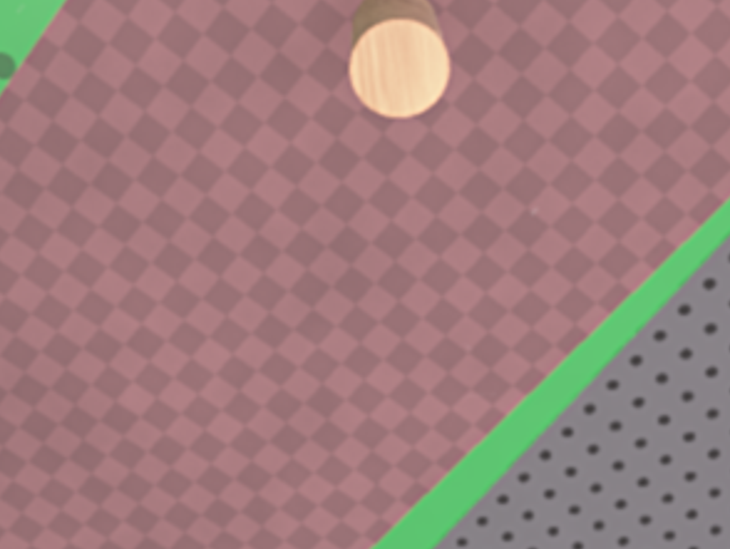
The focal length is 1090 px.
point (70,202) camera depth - 16 inches.
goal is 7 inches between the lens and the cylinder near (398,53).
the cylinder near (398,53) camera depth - 13 inches.
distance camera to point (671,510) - 56 inches.
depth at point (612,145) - 16 inches.
